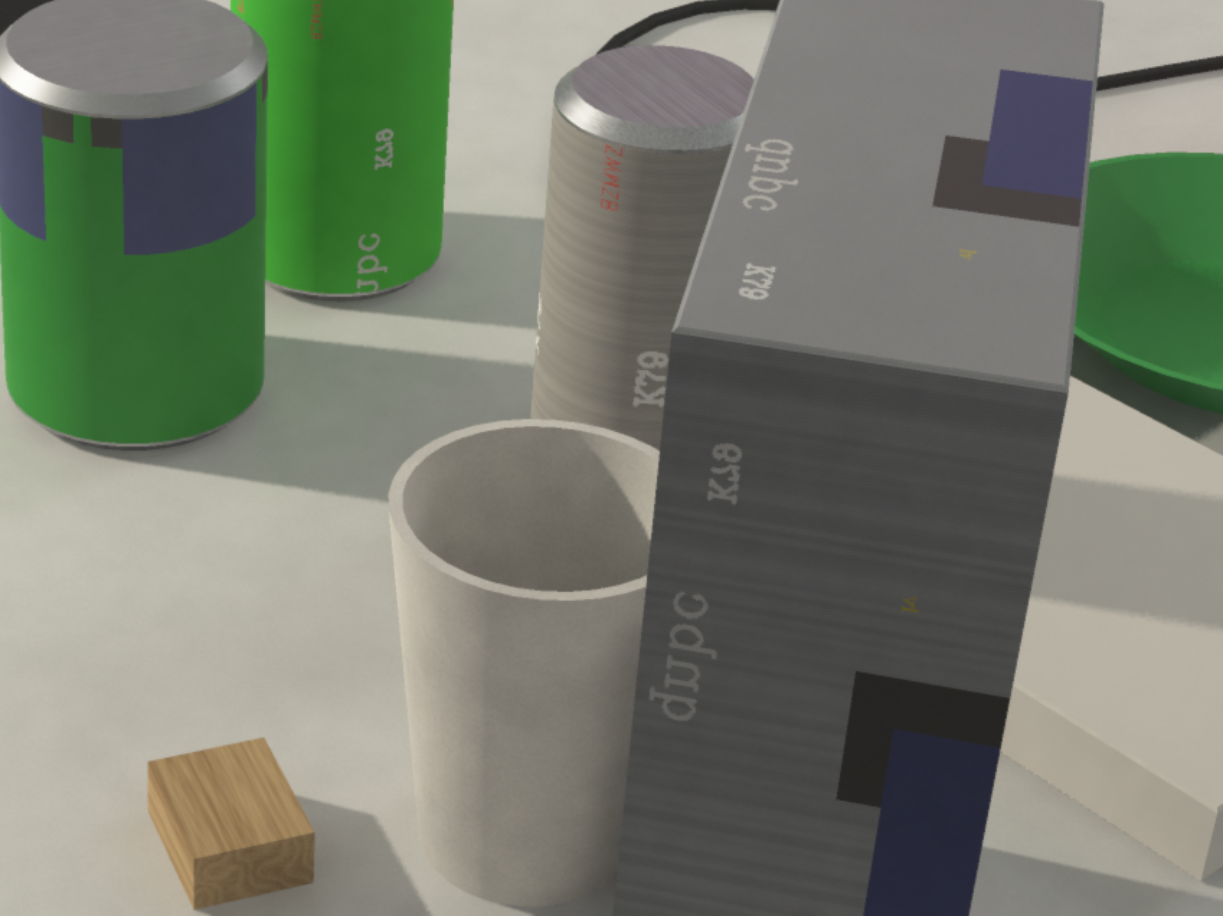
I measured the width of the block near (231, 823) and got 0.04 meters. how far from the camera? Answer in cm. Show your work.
Physical span ≈ 4.0 cm (your figure)
Edges: (162, 837), (299, 806)
Span in pixels = √((299 - 162)² + (837 - 806)²) = 140 px
Focal length ≈ 2850 px
Depth = focal length · physical span / span in pixels = 2850 · 4.0 / 140 = 81.4 cm
